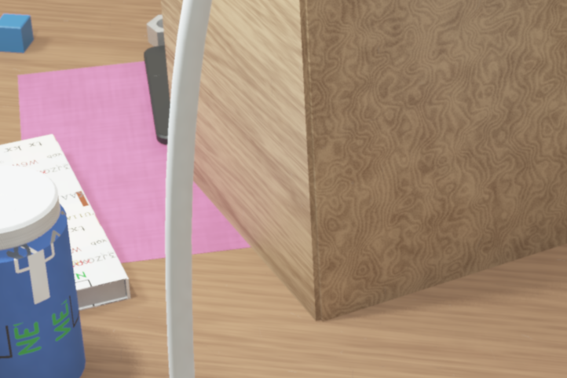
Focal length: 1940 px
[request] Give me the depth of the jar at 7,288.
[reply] 45.1 inches
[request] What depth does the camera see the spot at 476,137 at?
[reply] 49.1 inches
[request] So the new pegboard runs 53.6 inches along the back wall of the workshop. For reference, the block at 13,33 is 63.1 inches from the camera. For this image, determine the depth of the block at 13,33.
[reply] 63.1 inches
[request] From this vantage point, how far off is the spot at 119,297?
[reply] 51 inches
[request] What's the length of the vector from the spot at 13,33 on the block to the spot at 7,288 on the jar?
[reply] 19.6 inches
